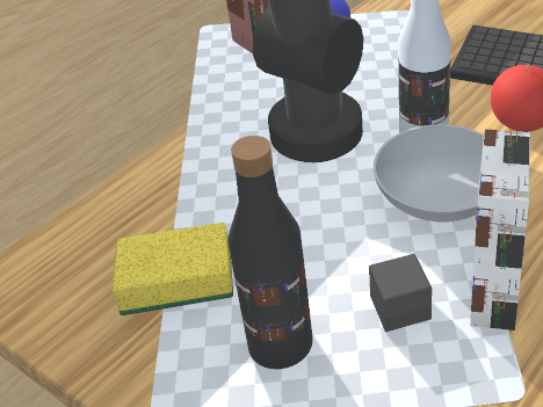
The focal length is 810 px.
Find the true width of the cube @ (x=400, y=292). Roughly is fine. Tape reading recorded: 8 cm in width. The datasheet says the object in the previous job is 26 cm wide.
8 cm.
